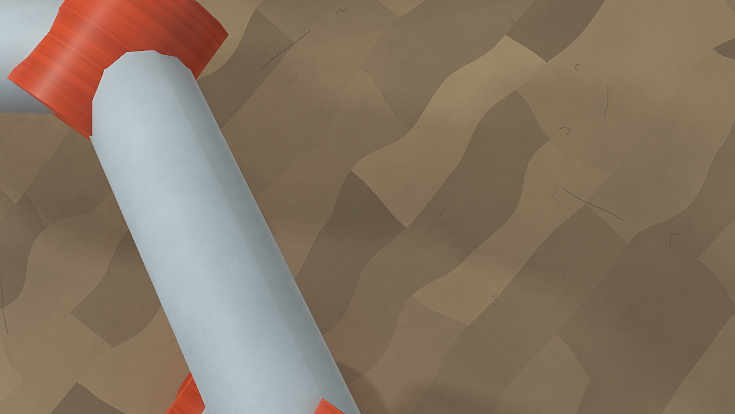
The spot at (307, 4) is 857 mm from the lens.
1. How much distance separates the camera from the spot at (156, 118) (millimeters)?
roughly 617 mm
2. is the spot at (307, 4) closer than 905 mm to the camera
yes
